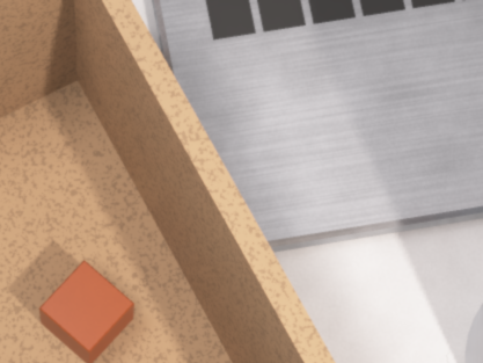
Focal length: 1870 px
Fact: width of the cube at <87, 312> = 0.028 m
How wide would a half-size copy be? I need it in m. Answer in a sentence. It works out to 0.014 m.
